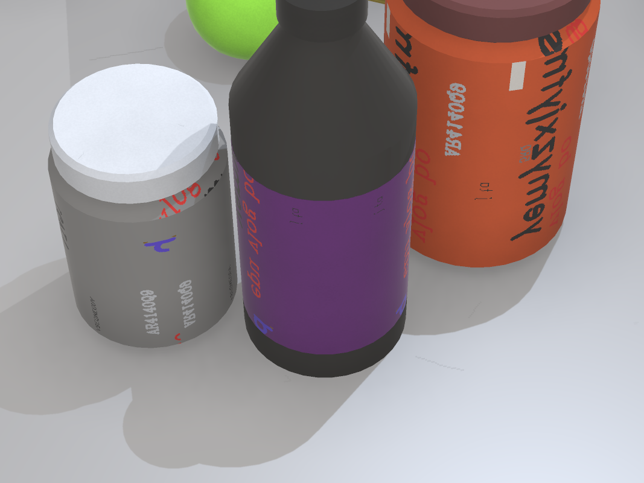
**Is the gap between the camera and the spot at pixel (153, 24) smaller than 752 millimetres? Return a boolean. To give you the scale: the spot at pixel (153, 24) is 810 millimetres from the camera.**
false

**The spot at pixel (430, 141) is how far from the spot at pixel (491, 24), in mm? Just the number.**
71

